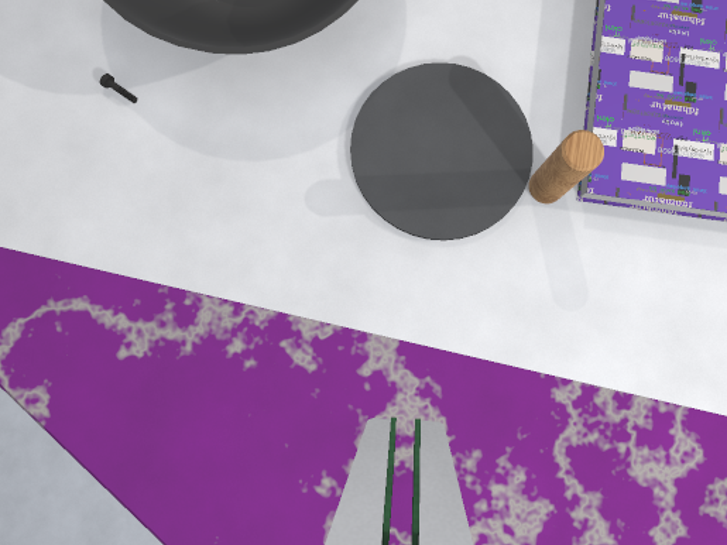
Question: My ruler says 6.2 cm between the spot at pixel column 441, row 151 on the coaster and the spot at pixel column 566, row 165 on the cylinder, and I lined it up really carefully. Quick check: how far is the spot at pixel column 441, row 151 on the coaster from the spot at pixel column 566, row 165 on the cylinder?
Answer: 6.2 cm

